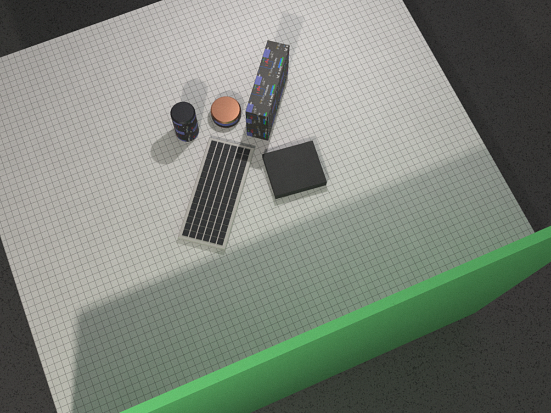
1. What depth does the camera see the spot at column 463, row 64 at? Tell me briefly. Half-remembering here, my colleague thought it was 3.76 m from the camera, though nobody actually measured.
Roughly 2.98 m from the viewpoint.
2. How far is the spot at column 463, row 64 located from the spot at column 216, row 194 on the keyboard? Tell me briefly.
Approximately 1.5 m.
